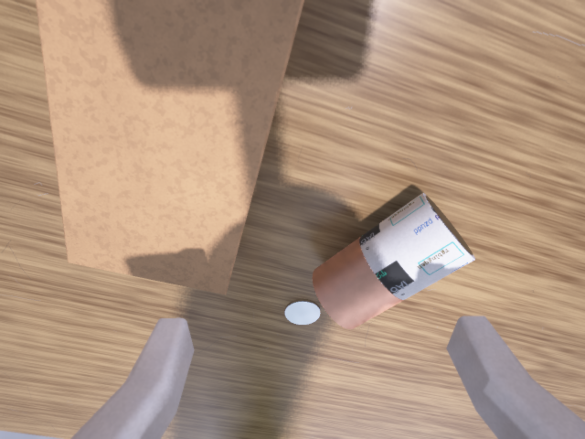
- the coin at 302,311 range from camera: 7.3 inches
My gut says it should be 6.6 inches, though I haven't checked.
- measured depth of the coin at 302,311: 7.3 inches
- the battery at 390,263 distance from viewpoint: 5.1 inches
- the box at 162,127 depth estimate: 4.1 inches
